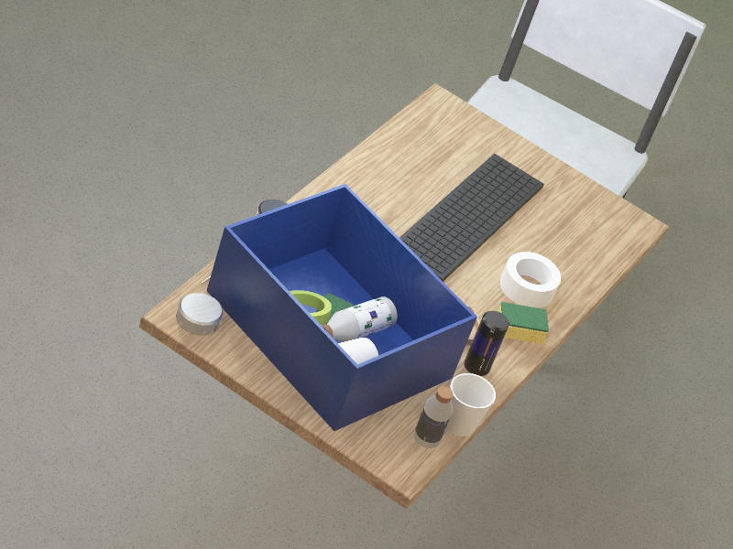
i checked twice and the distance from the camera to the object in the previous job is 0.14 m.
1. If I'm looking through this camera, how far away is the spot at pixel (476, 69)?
5.96 m
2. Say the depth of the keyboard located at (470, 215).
4.35 m
